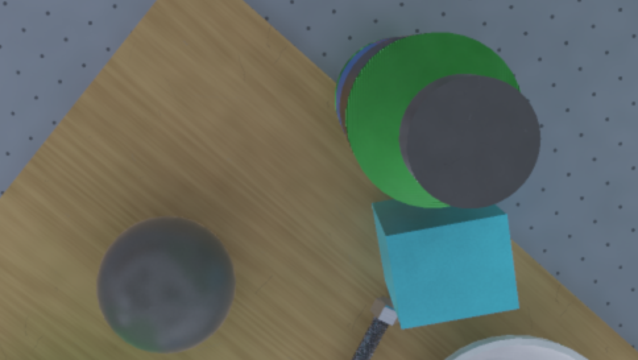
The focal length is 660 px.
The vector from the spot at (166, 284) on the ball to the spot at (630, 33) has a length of 9 in.
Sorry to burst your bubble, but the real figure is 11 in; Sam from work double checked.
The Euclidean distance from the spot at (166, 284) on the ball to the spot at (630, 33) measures 11 in.
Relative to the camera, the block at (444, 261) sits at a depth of 12 in.
